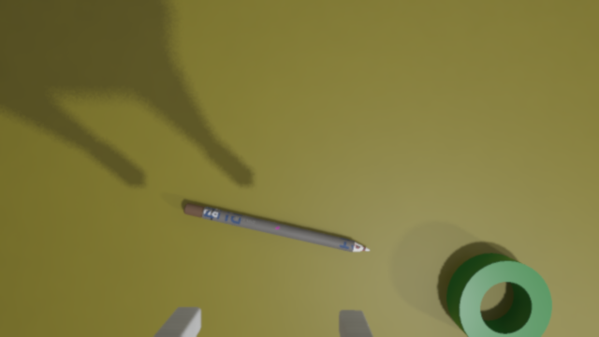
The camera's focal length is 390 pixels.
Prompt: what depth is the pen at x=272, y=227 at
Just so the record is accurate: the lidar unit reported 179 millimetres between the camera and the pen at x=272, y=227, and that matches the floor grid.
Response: In camera coordinates, the pen at x=272, y=227 has a depth of 179 millimetres.

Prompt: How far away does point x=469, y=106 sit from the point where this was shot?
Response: Measured from the camera, point x=469, y=106 is 186 millimetres away.

